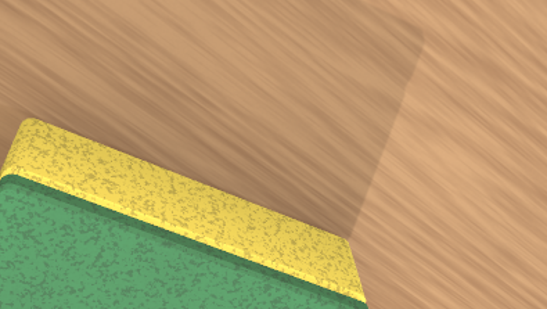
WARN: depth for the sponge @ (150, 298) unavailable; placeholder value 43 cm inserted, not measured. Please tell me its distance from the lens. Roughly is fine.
about 20 cm
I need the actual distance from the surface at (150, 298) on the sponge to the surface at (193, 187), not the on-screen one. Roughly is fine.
about 3 cm
